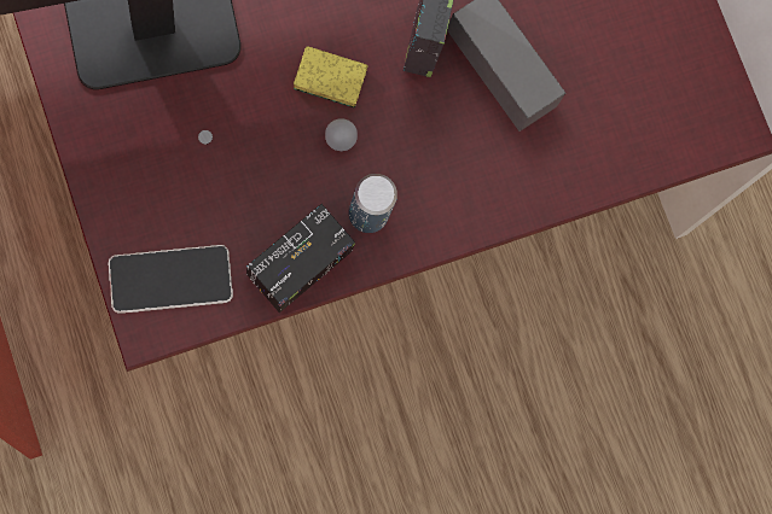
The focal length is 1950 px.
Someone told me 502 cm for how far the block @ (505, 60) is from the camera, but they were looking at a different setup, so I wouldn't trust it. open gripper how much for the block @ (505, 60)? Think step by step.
Depth: about 257.2 cm
Edges: (481, 76), (528, 43)
Size in the image = sqrt((528 - 481)^2 + (76 - 43)^2) = 57 px
Real size = depth * size in the image / focal length = 257.2 * 57 / 1950 = 7.5 cm
